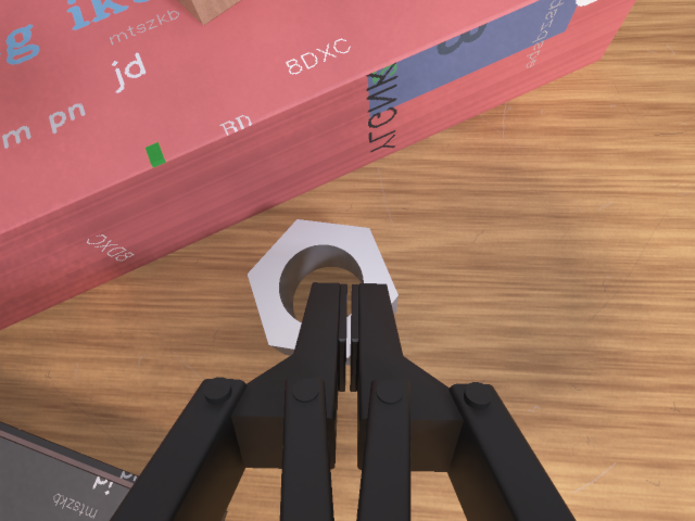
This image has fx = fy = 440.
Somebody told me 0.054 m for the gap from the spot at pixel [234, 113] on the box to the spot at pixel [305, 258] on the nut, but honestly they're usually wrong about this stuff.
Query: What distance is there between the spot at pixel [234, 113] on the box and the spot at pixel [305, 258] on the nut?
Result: Approximately 0.047 m
